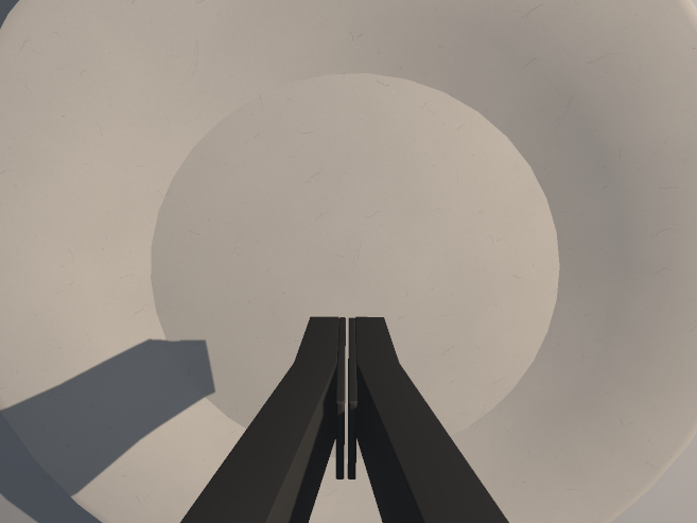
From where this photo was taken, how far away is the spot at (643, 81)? 13.4 cm
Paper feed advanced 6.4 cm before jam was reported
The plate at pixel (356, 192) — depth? 15.8 cm
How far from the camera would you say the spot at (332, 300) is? 16.9 cm
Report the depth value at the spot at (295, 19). 13.8 cm
